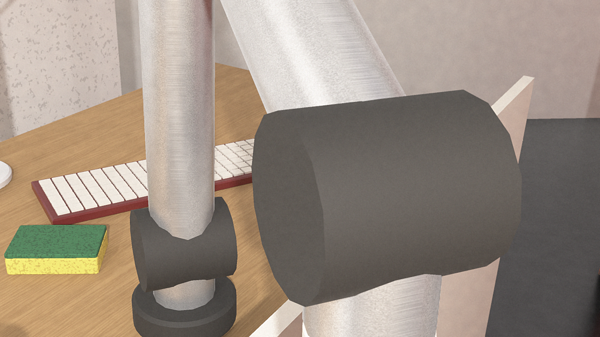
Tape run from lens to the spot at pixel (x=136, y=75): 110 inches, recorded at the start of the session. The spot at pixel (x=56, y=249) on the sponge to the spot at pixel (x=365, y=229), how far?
20.2 inches.
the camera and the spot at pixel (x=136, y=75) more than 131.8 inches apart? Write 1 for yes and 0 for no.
0
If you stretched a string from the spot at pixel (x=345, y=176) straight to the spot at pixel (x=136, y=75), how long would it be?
105.9 inches.
